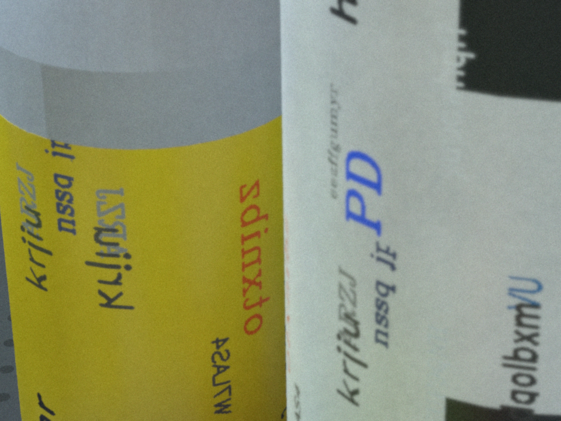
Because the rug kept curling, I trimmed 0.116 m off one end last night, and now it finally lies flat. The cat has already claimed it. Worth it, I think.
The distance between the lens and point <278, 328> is 0.357 m.
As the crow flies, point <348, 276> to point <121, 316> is 0.089 m.
